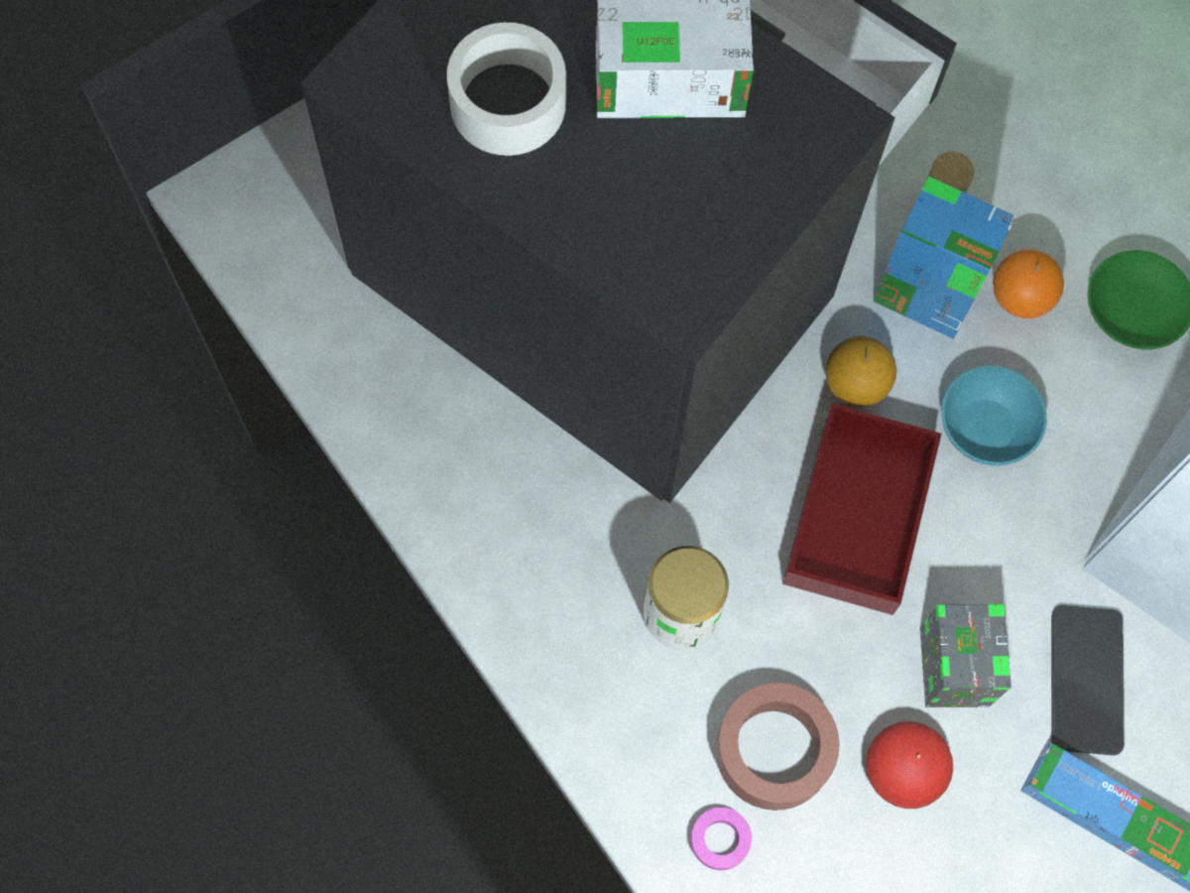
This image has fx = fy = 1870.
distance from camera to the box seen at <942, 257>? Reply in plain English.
Estimated at 1.77 metres.
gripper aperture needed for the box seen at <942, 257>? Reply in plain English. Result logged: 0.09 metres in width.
It's 0.09 metres, as stated.
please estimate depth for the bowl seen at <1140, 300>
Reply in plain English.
1.93 metres.
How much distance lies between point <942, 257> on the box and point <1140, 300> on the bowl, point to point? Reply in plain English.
It comes to 0.28 metres.
